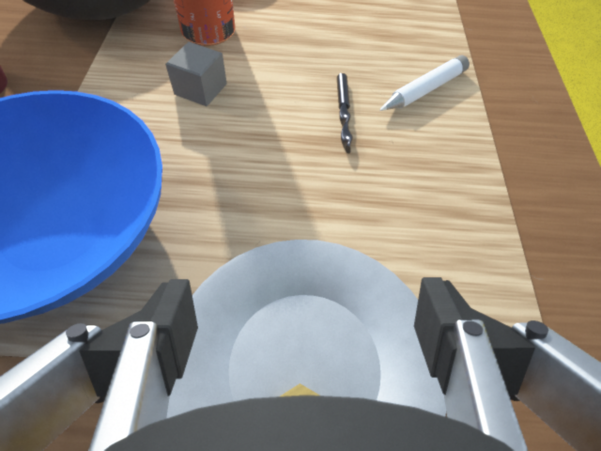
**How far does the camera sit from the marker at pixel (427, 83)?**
352 mm.

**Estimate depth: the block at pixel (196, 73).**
320 mm.

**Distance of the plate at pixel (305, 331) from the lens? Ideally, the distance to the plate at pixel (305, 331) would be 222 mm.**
242 mm.

